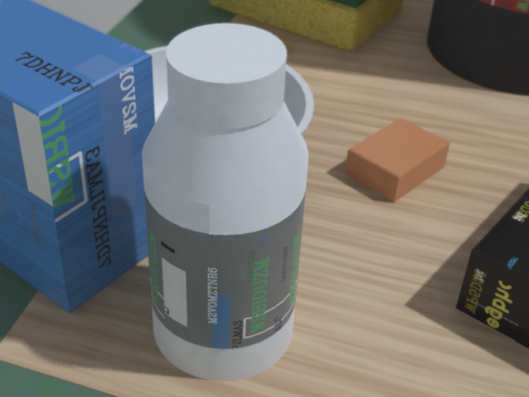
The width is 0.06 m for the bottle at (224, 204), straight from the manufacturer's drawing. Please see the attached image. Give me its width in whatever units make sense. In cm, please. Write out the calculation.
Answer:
Actual size = 6.0 cm (as stated)
Answer: 6.0 cm
